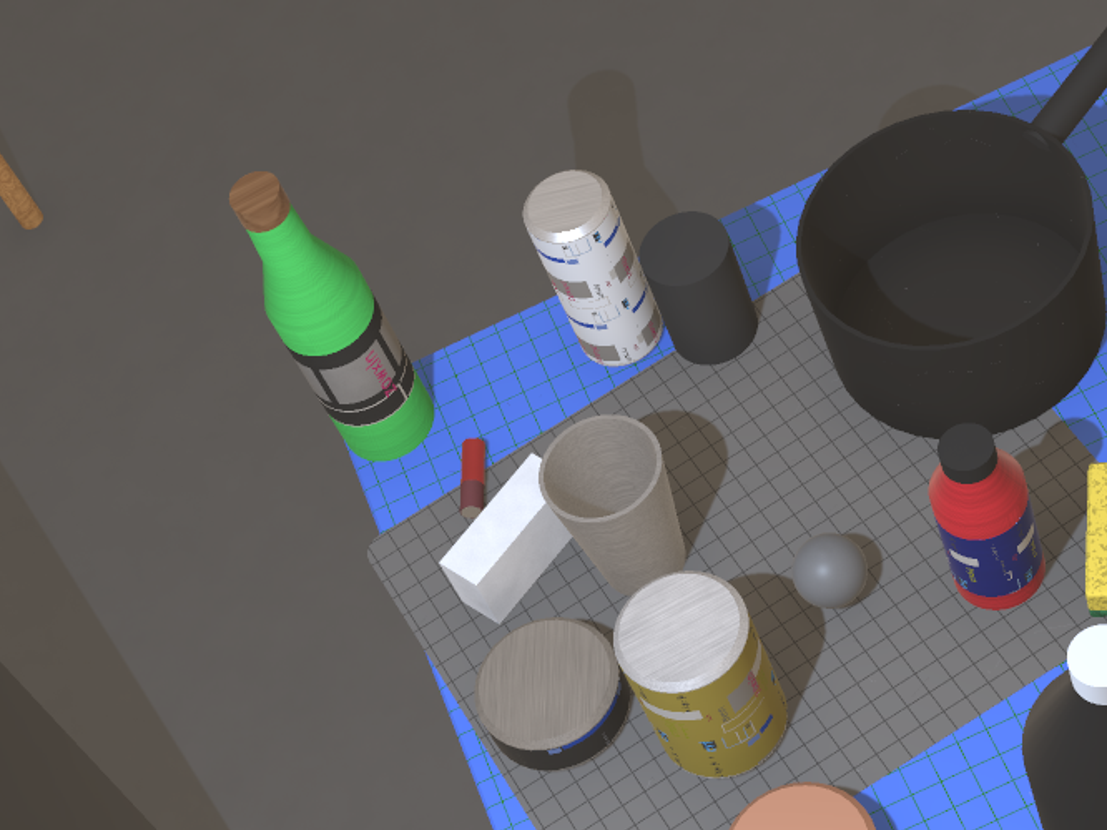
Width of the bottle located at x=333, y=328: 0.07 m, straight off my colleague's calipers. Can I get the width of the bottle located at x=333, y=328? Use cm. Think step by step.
True size ≈ 7.0 cm (from the question)
So the width is 7.0 cm.
